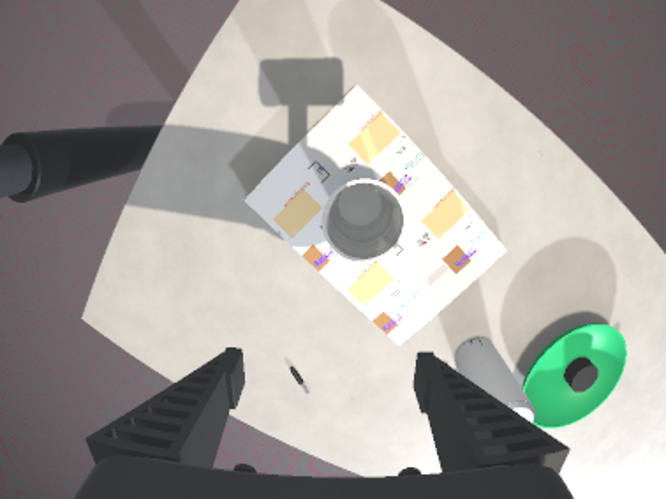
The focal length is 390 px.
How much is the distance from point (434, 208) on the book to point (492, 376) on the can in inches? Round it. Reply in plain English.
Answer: The 3D distance between point (434, 208) on the book and point (492, 376) on the can comes to 7 in.
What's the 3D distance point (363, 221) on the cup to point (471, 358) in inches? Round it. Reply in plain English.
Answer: The direct distance between point (363, 221) on the cup and point (471, 358) works out to 8 in.
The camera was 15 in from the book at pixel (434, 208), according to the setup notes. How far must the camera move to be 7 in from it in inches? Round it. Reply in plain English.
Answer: It works out to 8 in.
